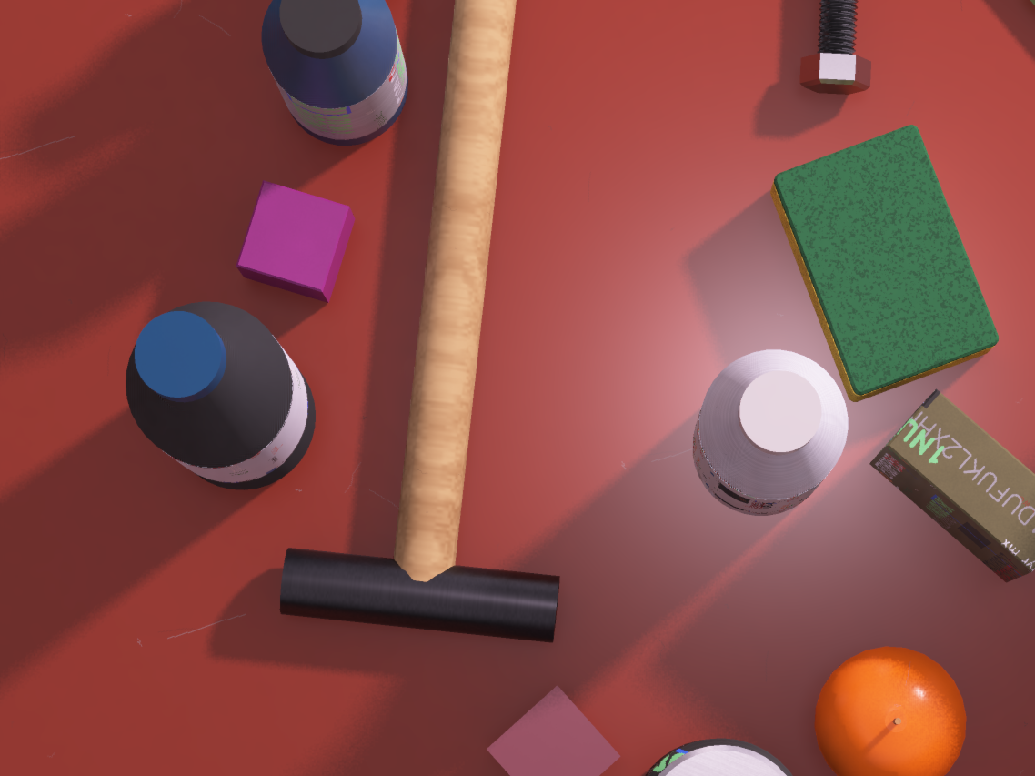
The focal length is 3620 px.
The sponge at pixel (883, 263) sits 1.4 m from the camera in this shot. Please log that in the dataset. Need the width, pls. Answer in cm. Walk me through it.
Distance = 140.0 cm (given)
Edges: (807, 292), (959, 234)
Apparent size = √((959 − 807)² + (292 − 234)²) = 163 px
Physical size = distance × apparent size / focal length = 140.0 × 163 / 3620 = 6.3 cm
